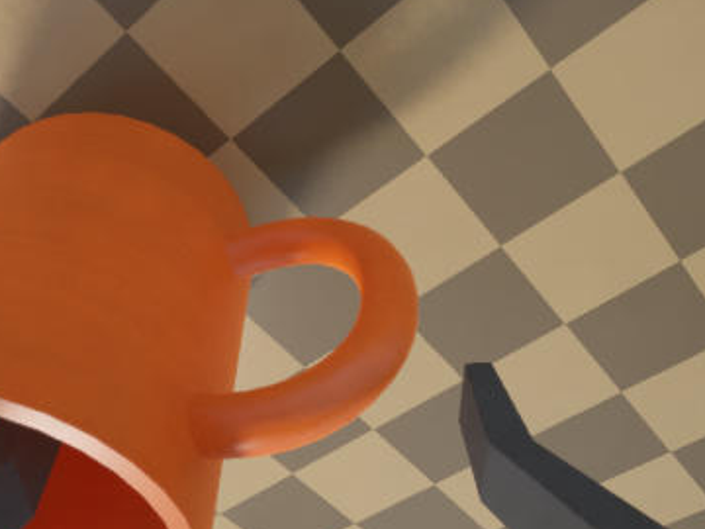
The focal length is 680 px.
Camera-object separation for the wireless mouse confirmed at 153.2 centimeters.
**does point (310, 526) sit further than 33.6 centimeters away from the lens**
Nope.

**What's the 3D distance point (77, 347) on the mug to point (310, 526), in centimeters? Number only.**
16.2

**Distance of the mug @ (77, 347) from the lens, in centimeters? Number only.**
9

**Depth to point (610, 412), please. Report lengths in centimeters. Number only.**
20.5

